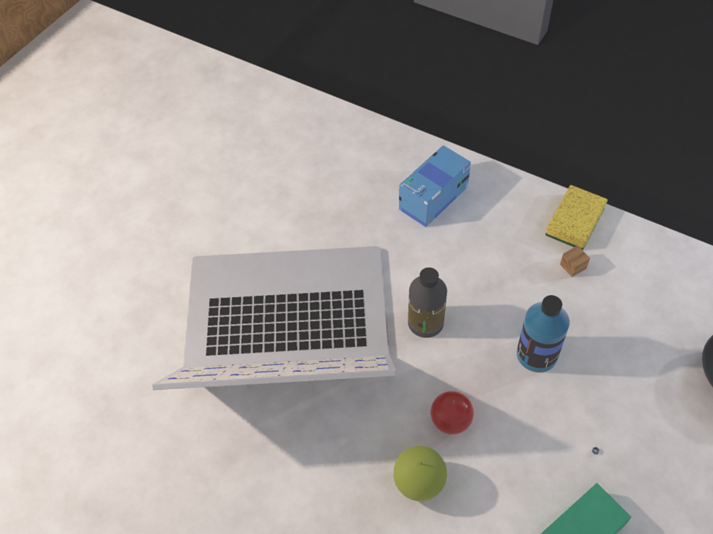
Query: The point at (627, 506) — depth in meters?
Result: 1.22 m
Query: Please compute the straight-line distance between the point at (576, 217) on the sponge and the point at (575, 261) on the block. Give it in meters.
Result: 0.1 m
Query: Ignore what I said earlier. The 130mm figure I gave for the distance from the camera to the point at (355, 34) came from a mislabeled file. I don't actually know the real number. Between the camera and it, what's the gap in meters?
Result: 2.79 m
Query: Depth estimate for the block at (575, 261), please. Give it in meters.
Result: 1.43 m
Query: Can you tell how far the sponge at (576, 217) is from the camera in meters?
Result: 1.49 m
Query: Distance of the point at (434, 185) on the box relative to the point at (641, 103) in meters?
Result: 1.36 m
